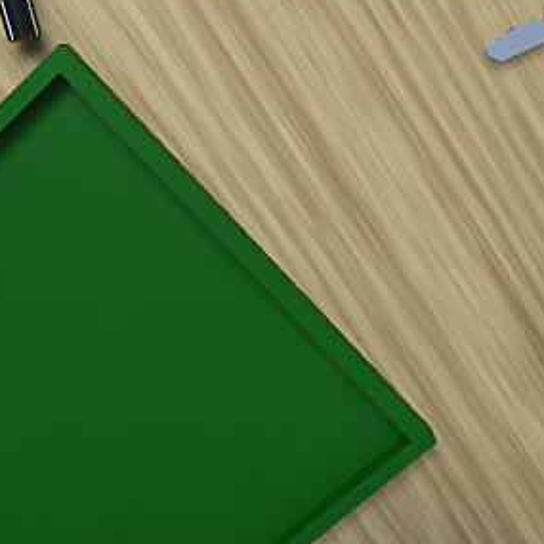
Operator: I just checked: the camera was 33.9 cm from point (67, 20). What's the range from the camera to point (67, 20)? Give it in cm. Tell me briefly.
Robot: The stated value is 33.9 cm.
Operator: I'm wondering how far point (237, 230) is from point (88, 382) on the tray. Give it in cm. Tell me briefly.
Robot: It comes to 10.5 cm.
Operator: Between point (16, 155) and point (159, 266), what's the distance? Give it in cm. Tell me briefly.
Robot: I get 8 cm.
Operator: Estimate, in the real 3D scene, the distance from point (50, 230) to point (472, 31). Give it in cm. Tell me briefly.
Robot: I get 20.7 cm.
